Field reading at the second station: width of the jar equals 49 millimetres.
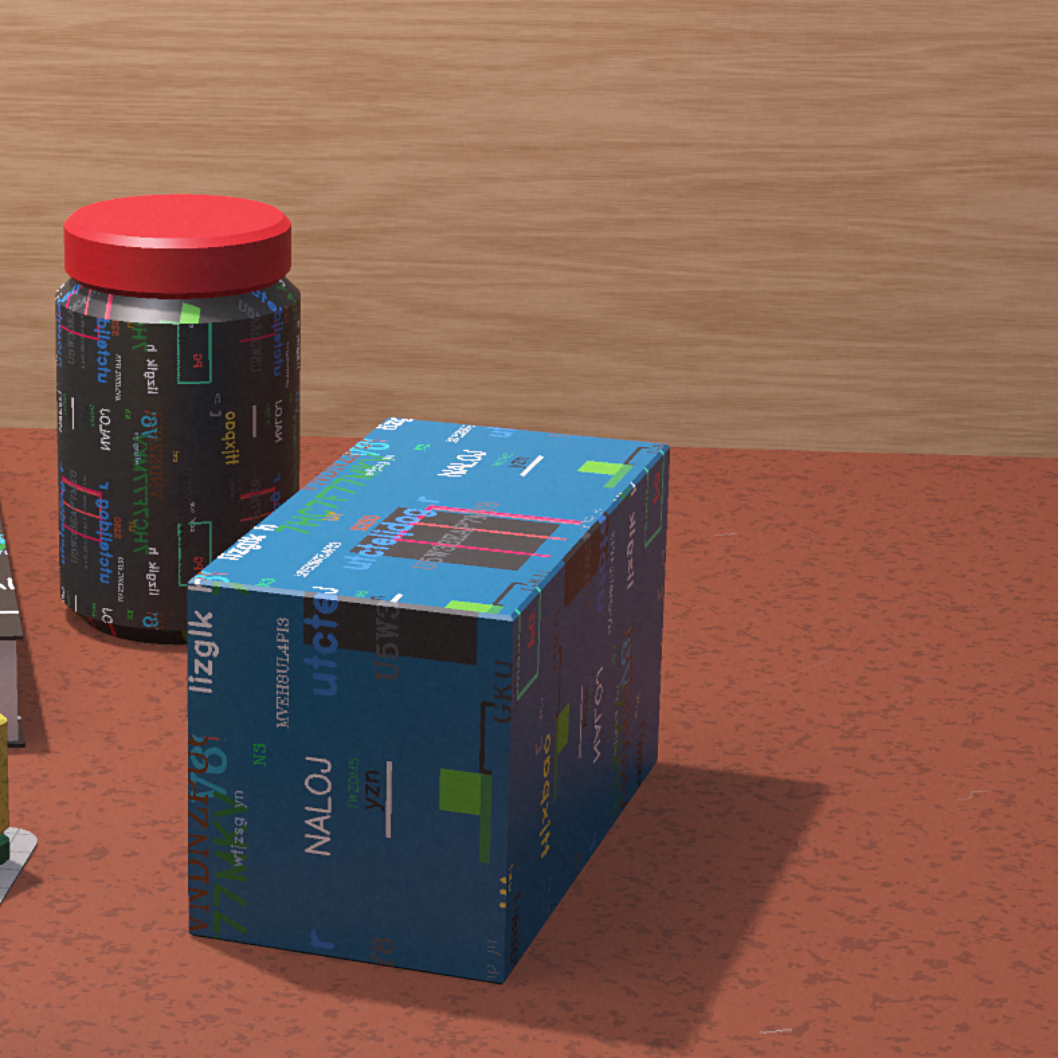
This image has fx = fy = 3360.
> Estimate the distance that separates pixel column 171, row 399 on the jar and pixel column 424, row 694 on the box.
In the real scene, pixel column 171, row 399 on the jar and pixel column 424, row 694 on the box are separated by 158 millimetres, point to point.
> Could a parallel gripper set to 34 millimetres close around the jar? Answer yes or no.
No
